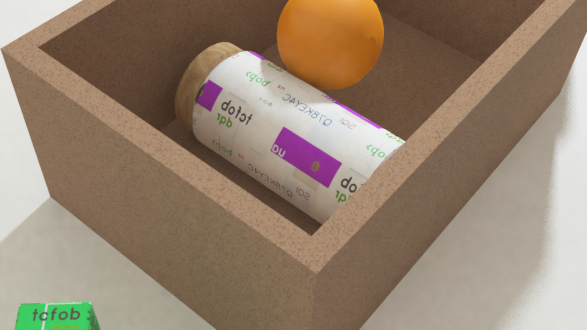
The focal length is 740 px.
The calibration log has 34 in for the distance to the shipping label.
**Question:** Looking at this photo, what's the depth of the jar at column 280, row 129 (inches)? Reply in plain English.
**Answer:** I'd estimate 17 in.

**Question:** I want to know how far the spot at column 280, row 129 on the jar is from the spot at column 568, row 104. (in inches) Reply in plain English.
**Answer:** Looks like 9 in.

